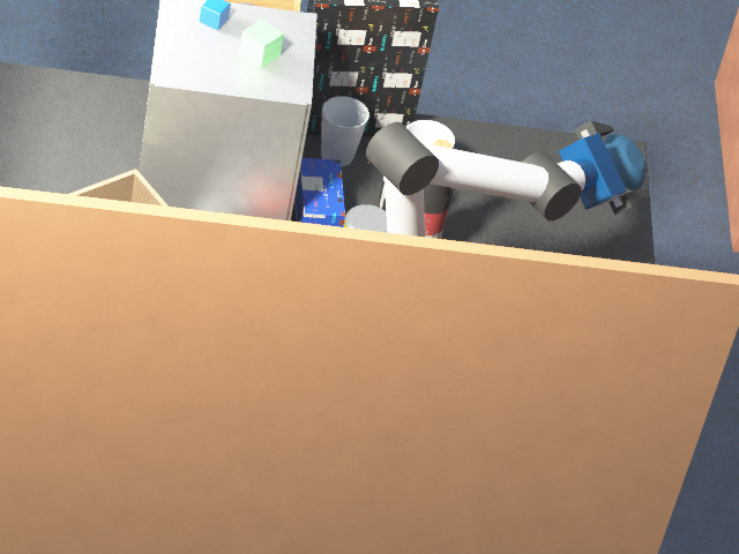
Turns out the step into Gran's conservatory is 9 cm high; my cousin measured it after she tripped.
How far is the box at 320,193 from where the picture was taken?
roughly 431 cm
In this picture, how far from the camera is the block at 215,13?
roughly 415 cm
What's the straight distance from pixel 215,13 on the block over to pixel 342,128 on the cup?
roughly 35 cm
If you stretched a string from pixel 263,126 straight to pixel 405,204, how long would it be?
roughly 30 cm
